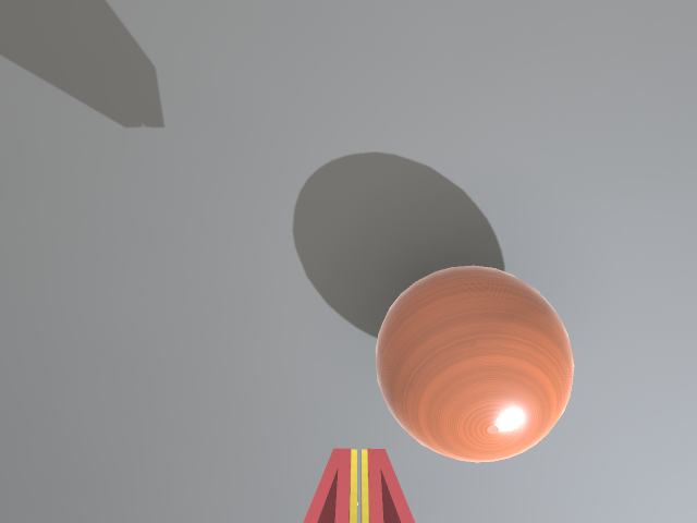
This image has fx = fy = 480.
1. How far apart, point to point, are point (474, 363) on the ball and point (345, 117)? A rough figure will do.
approx. 9 cm
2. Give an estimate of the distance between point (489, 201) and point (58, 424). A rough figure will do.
approx. 22 cm
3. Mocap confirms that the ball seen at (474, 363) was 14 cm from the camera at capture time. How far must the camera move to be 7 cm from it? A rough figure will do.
7 cm
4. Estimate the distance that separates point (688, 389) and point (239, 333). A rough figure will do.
approx. 20 cm
